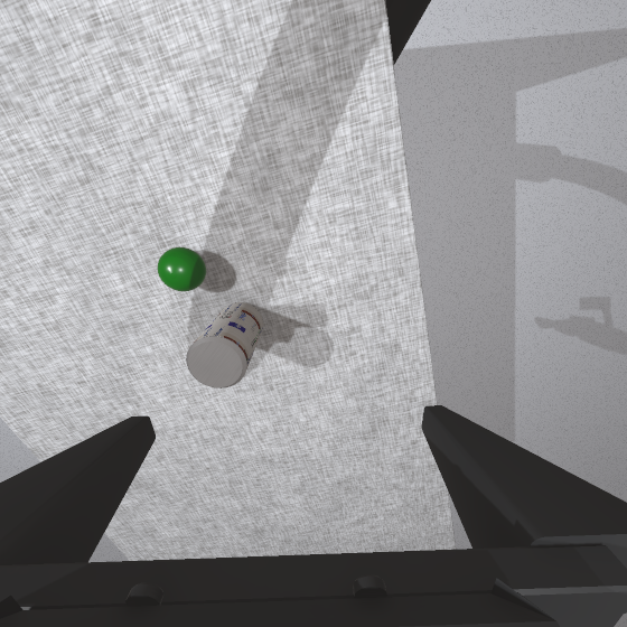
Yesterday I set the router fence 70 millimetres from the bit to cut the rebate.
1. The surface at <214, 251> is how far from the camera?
359 millimetres.
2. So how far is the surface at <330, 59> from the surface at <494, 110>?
1195 millimetres.
